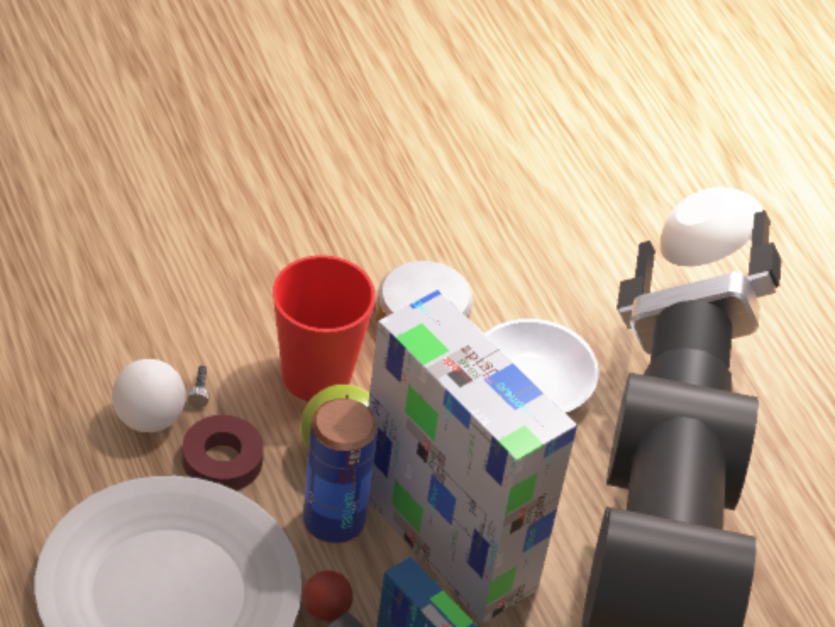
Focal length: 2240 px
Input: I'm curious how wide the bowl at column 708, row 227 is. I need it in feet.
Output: About 0.3 ft
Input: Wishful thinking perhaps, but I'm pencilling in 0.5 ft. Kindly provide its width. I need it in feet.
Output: About 0.3 ft
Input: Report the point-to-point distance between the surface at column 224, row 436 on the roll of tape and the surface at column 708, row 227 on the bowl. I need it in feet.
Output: About 1.5 ft
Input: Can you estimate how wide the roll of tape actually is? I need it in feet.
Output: About 0.2 ft
